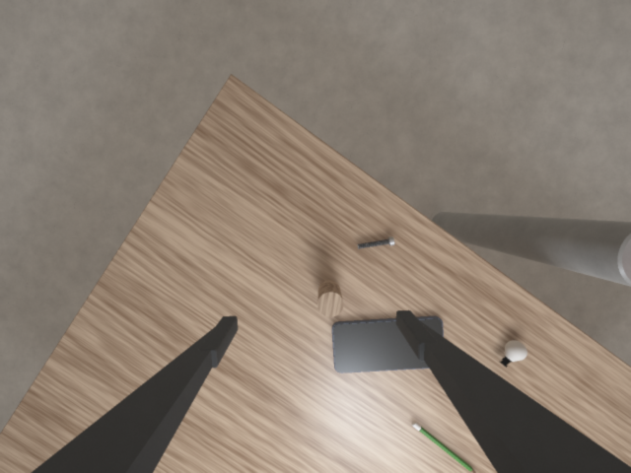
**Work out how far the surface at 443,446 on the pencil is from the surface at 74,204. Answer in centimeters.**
131.9 centimetres

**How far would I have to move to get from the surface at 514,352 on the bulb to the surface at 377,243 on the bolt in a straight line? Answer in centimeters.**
24 centimetres

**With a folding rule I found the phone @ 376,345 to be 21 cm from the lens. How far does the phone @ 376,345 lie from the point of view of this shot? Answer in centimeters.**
21 centimetres

